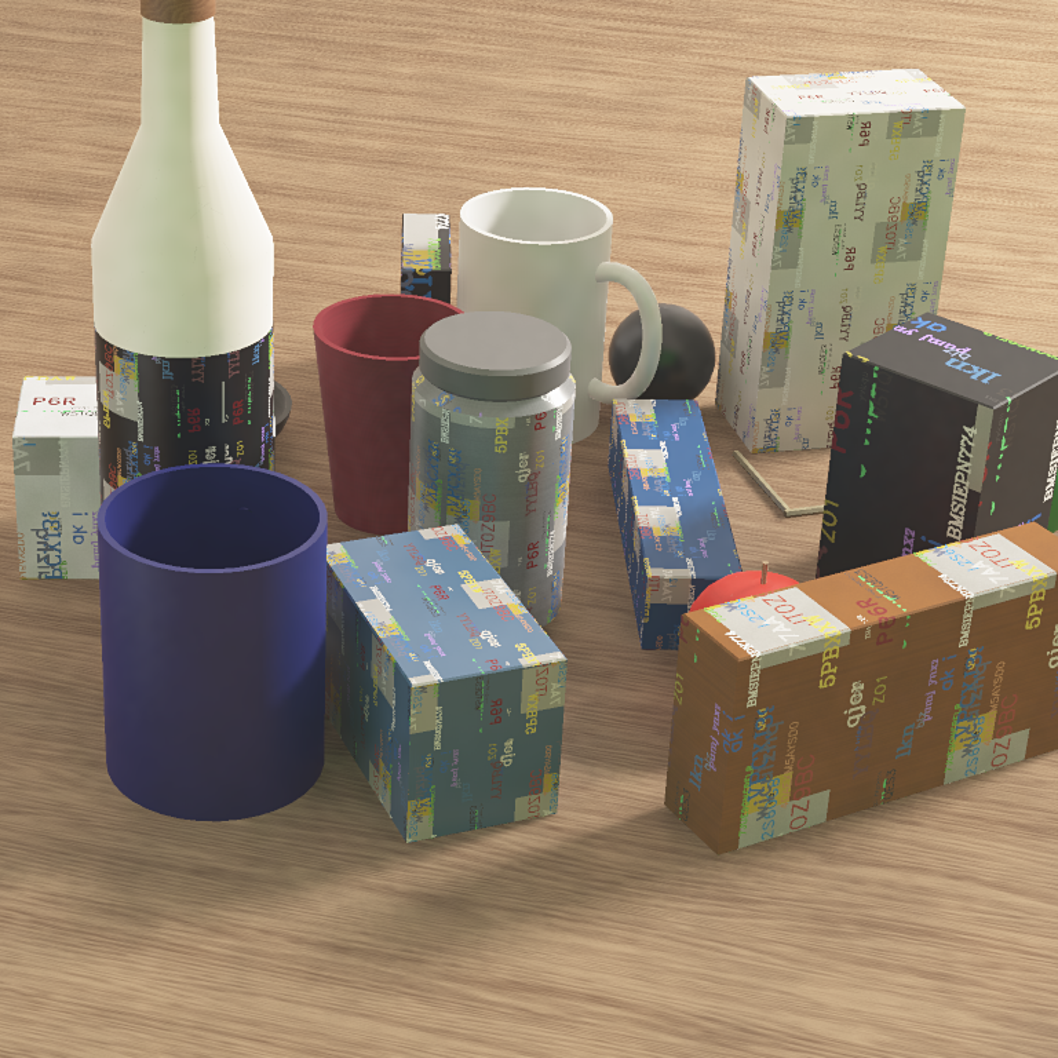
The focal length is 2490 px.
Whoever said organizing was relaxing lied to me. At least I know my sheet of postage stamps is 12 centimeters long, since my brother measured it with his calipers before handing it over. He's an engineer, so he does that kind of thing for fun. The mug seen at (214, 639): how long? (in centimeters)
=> 14.5
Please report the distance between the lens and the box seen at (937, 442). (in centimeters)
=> 109.2
